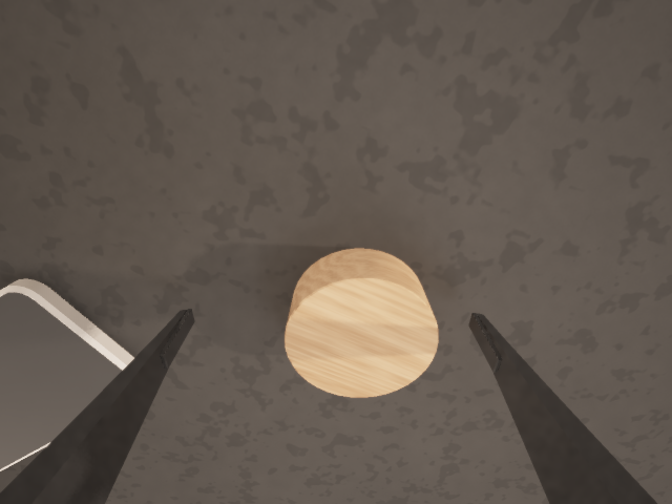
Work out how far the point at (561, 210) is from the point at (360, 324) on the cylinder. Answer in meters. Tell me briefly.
I get 0.082 m.

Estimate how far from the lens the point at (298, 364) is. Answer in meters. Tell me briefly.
It's 0.12 m away.

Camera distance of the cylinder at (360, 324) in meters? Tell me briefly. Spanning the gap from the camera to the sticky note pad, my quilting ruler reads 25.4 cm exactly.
It's roughly 0.112 m from the lens.

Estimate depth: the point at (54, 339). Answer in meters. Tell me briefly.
0.135 m or so.

